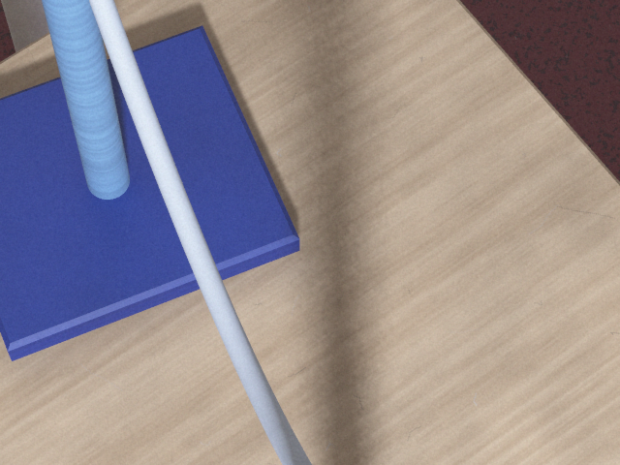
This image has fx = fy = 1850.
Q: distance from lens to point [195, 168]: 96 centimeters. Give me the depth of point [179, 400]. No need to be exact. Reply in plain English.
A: The depth is 93 centimeters.
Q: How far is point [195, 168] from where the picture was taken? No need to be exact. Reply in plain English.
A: 96 centimeters, going by the figure you gave.
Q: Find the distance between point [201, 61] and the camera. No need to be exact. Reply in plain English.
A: The depth is 98 centimeters.
